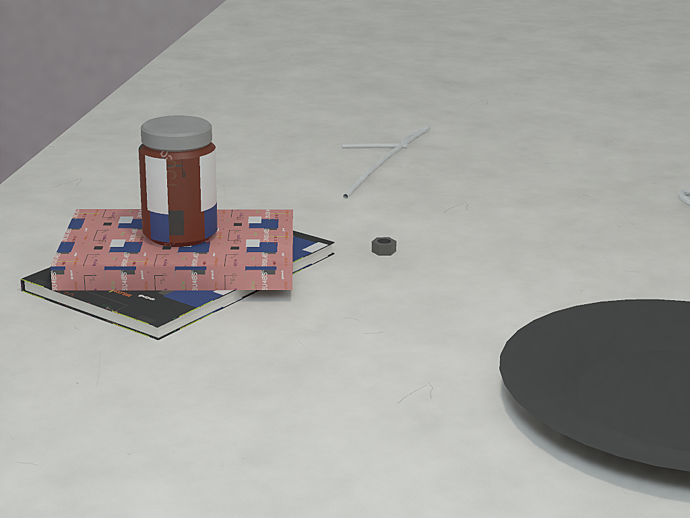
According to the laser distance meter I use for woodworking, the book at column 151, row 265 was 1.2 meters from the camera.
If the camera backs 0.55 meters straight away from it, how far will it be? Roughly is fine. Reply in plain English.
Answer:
Going by the figure you gave, it's 1.75 meters.
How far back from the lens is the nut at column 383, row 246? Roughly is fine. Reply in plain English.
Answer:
It's 1.33 meters away.
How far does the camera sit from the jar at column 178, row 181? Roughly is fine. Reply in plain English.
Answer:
Depth: 1.21 meters.
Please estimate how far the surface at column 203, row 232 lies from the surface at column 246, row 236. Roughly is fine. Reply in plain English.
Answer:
0.05 meters
